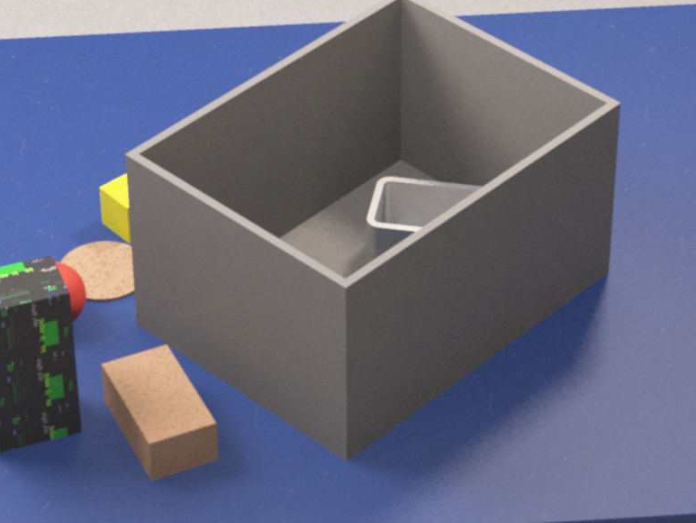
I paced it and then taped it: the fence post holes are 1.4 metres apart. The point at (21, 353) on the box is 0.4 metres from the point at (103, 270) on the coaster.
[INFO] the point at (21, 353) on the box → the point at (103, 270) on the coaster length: 0.4 metres
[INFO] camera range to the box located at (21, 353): 3.6 metres
